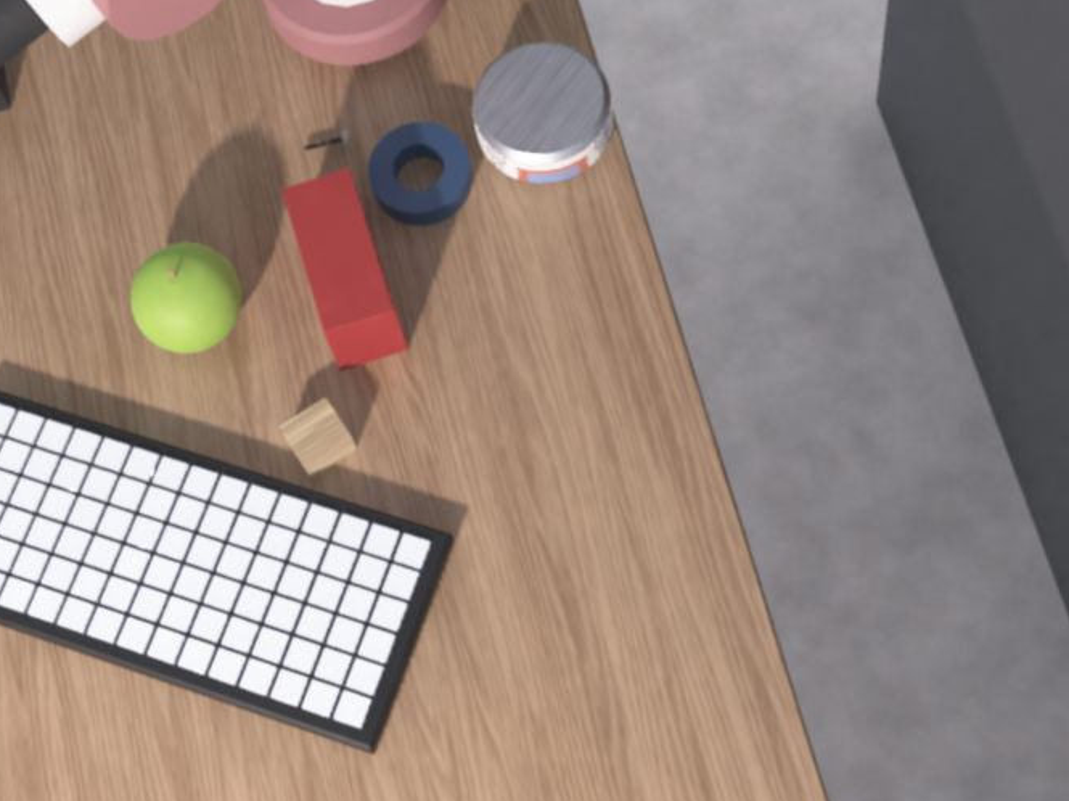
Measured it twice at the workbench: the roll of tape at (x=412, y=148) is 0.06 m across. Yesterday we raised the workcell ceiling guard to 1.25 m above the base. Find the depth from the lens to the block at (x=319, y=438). The camera is 1.28 m from the block at (x=319, y=438).
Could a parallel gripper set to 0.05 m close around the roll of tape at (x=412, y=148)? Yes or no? No.
